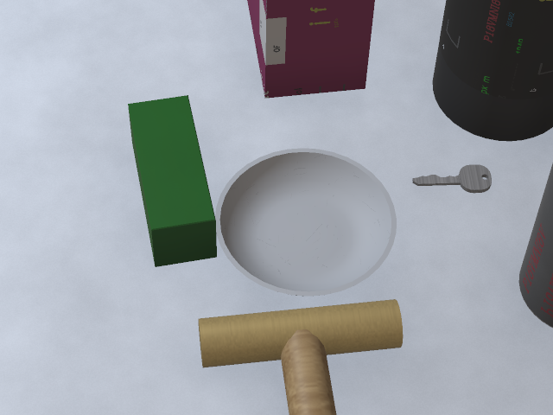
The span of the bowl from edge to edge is 10.4 centimetres.
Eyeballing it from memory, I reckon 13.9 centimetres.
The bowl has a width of 10.4 centimetres.
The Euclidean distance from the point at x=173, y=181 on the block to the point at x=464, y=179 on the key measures 18.1 centimetres.
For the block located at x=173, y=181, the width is 3.8 centimetres.
